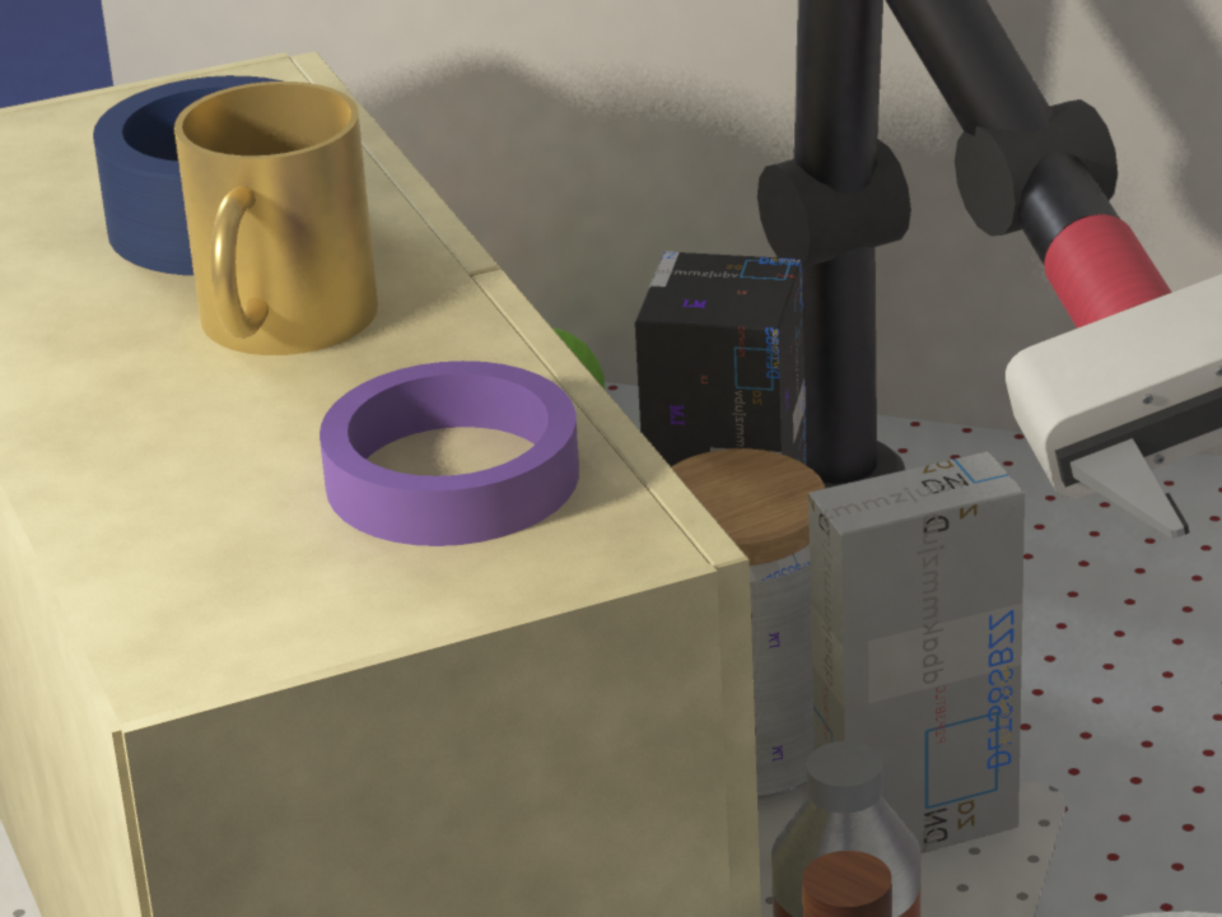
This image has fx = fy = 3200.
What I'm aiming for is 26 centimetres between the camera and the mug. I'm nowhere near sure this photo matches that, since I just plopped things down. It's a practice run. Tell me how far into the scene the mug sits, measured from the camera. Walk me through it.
Real span ≈ 7.2 cm
Opposite edges: (188, 229), (366, 207)
Span in pixels = sqrt((366 - 188)^2 + (229 - 207)^2) = 179 px
Depth = focal length * real span / span in pixels = 3200 * 7.2 / 179 = 128.7 cm
